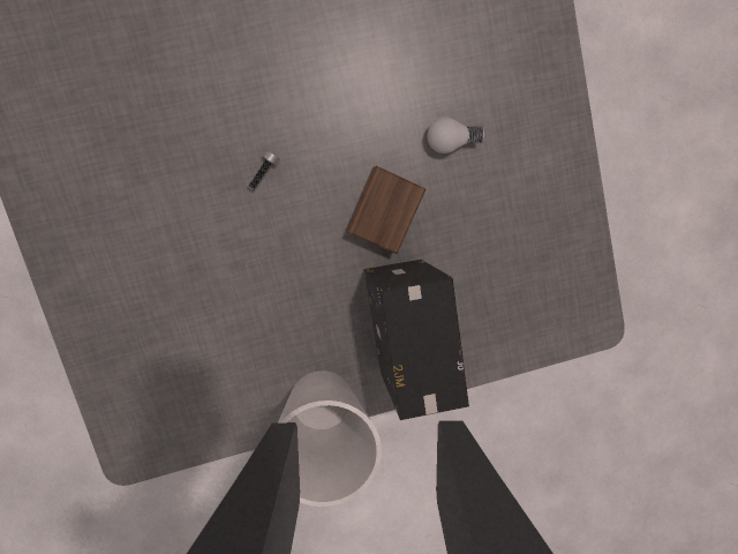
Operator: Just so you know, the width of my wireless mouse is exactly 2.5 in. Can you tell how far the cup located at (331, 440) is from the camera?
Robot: 15.1 in
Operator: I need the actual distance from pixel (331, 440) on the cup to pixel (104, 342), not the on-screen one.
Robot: 7 in
